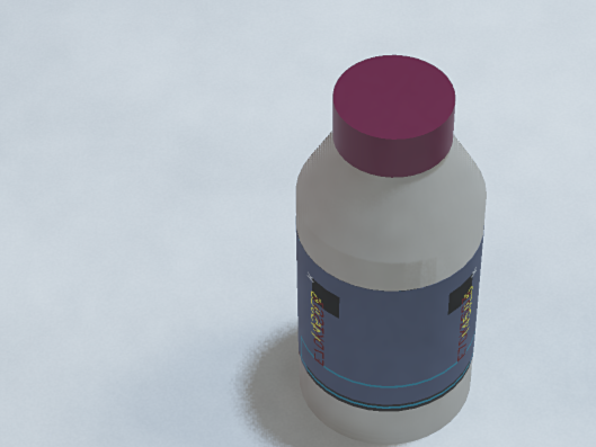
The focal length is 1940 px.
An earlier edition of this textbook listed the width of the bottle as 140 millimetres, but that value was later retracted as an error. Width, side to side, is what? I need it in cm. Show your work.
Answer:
Distance from the camera ≈ 50.1 cm
Endpoints: (296, 249), (481, 249)
Apparent size = 481 − 296 = 185 px
Physical size = distance from the camera × apparent size ÷ focal length = 50.1 × 185 ÷ 1940 = 4.8 cm
